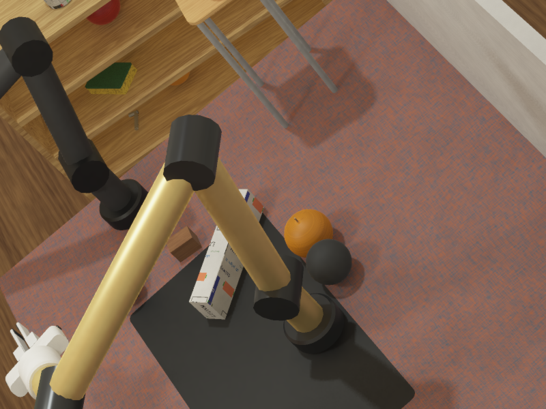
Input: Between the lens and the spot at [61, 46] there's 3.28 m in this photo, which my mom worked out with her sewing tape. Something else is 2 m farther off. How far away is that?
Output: 5.28 m.
